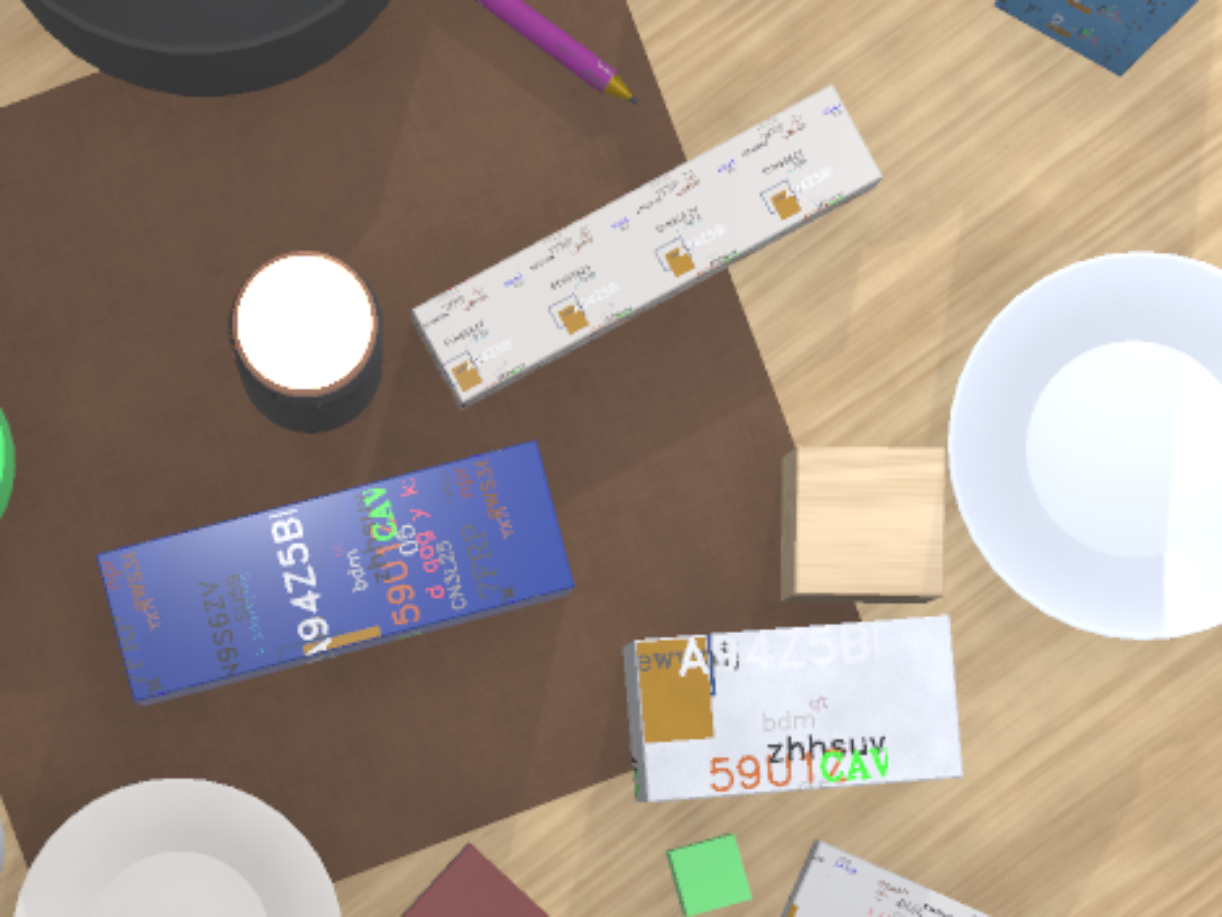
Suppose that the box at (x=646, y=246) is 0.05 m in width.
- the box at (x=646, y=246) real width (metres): 0.05
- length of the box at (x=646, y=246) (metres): 0.22
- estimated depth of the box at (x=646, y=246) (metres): 1.81
